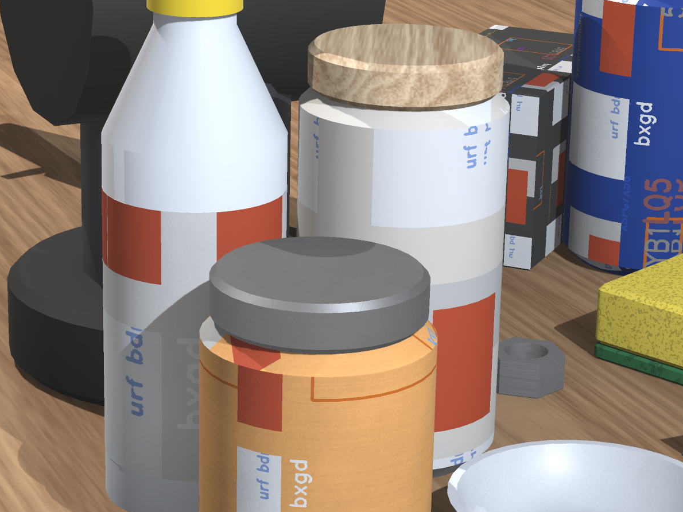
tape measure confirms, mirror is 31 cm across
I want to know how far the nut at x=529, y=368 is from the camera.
About 81.4 cm from the camera.
